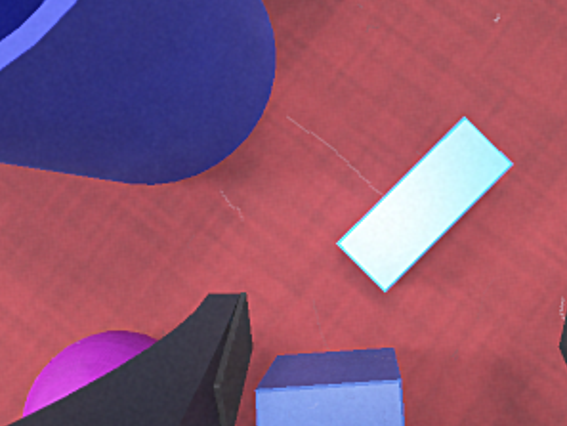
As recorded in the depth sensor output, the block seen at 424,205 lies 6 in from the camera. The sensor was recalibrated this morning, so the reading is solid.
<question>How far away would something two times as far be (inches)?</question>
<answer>12 in</answer>
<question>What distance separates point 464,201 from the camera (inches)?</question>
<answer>5.9 in</answer>
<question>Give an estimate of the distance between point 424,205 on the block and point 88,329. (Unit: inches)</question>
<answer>4.5 in</answer>
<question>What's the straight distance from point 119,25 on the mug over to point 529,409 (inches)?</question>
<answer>6.3 in</answer>
